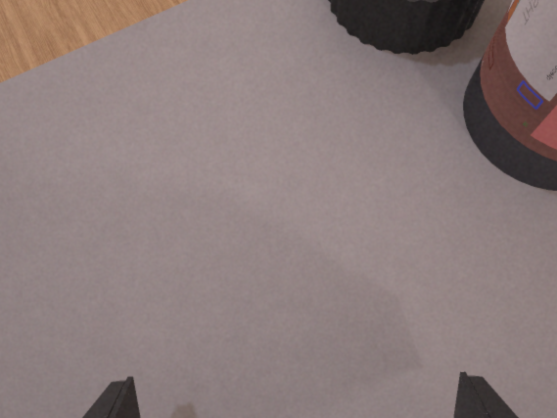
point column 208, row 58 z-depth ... 15.7 cm
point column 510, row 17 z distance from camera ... 11.4 cm
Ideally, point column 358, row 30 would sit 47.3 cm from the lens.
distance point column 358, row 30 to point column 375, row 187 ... 5.5 cm
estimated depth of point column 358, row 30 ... 15.5 cm
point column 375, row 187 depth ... 13.7 cm
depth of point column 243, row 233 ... 13.3 cm
